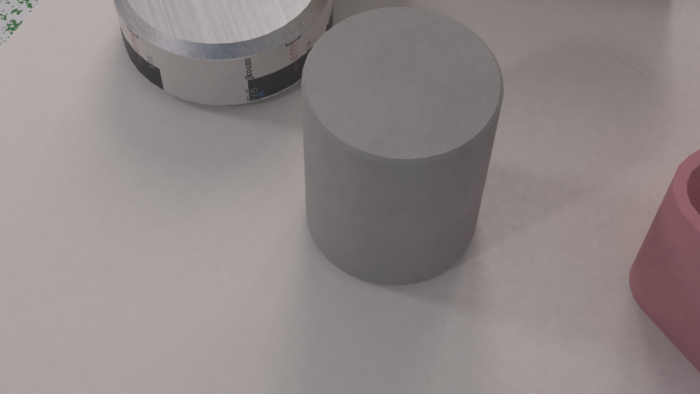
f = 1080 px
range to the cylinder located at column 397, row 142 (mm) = 318
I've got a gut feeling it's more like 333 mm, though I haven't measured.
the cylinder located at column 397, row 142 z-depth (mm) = 318
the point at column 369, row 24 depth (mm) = 343
